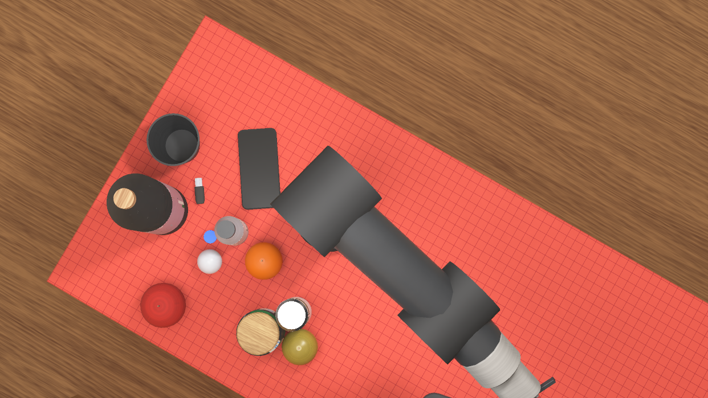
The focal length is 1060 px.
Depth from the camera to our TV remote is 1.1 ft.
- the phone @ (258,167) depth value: 6.1 ft
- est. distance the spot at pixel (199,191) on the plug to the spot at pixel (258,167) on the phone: 0.4 ft
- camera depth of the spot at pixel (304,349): 5.9 ft
